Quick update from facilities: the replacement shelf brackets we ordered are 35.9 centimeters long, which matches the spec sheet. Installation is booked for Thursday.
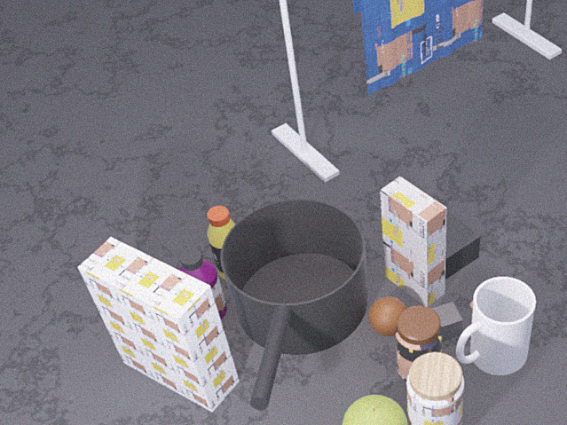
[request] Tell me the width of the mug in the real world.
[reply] 8.1 centimeters
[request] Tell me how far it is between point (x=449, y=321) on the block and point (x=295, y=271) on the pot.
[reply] 26.3 centimeters
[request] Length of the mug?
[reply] 13.3 centimeters
